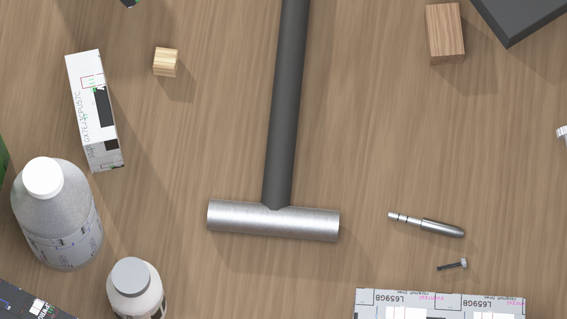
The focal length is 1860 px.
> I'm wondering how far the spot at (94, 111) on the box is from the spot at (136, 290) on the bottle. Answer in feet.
0.5 ft.
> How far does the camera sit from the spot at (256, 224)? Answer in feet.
5.1 ft.
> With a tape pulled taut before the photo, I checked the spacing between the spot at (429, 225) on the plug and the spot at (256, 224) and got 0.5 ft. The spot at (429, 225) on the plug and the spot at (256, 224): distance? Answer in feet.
0.5 ft.
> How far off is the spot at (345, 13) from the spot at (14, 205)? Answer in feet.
1.2 ft.
